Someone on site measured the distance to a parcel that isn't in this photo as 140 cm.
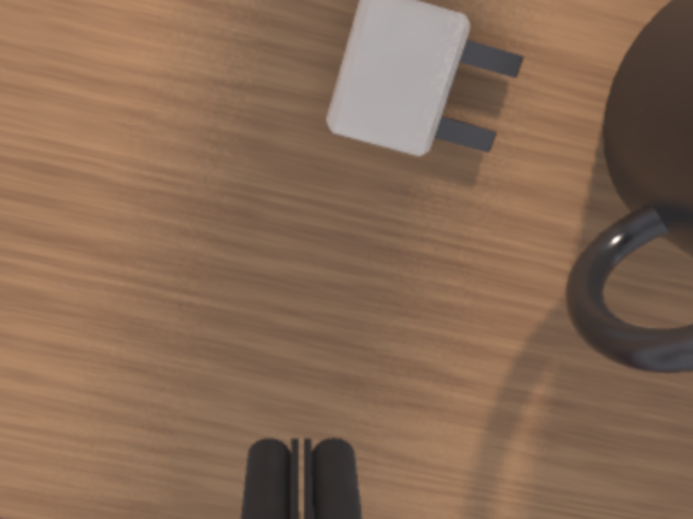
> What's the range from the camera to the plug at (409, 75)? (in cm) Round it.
21 cm.
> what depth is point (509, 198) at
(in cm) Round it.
24 cm.
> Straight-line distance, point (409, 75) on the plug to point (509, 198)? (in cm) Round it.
5 cm.
